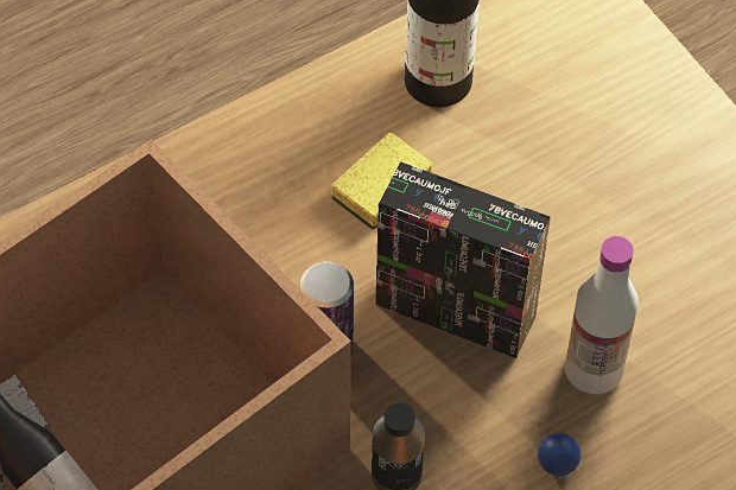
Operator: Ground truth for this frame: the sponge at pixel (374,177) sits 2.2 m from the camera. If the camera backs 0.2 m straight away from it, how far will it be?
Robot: 2.4 m
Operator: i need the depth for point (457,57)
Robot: approximately 2.21 m
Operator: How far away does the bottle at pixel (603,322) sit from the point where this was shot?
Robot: approximately 1.99 m
